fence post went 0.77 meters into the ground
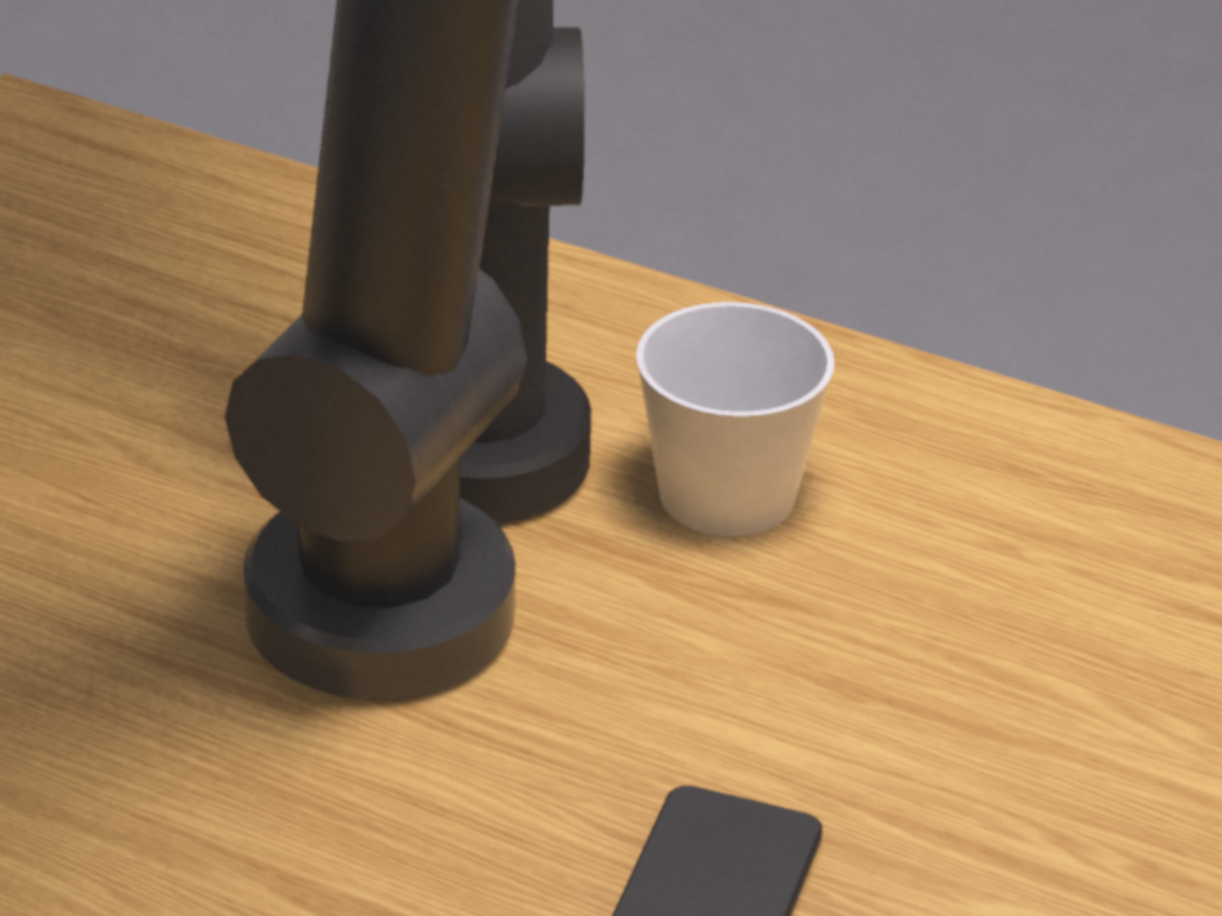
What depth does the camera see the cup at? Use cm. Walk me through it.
Actual size ~ 8.2 cm
Endpoints: (643, 393), (812, 442)
Apparent size = sqrt((812 - 643)**2 + (442 - 393)**2) = 176 px
Focal length ~ 3640 px
Depth = focal length * actual size / apparent size = 3640 * 8.2 / 176 = 169.6 cm
